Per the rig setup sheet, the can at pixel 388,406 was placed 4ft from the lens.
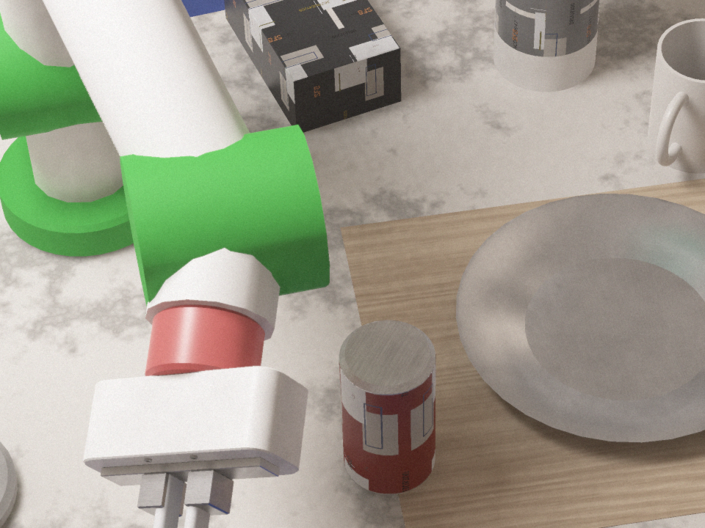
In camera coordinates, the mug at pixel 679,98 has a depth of 5ft.
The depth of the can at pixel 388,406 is 4ft.
